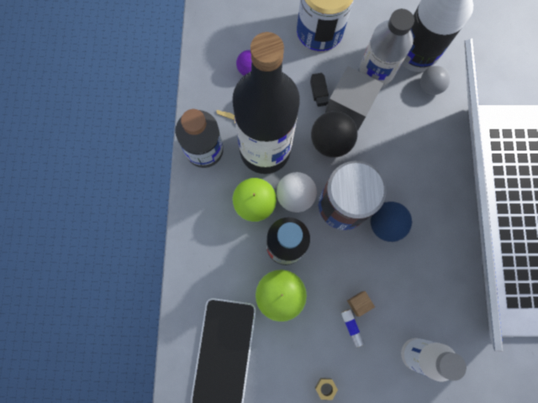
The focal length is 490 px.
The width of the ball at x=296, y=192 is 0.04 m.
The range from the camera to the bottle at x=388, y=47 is 0.47 m.
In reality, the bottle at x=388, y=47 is 0.04 m wide.
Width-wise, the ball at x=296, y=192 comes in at 0.04 m.
